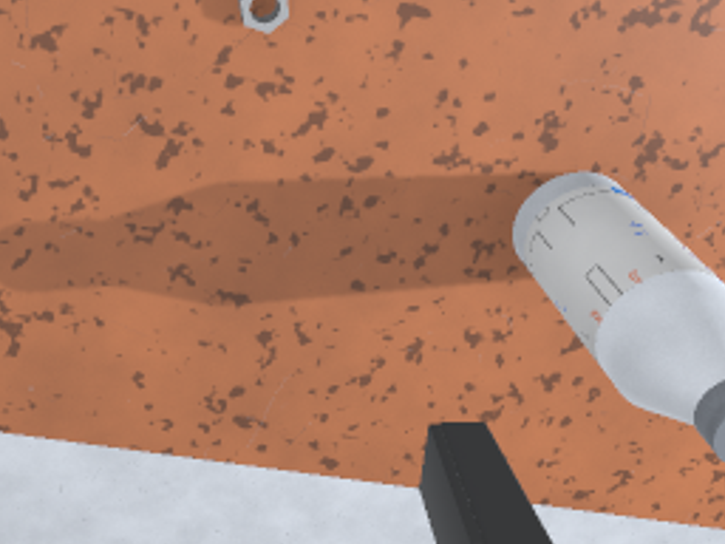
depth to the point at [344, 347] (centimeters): 50.5
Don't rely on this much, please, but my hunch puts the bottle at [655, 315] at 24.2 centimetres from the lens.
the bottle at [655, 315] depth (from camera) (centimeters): 39.2
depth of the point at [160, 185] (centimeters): 43.4
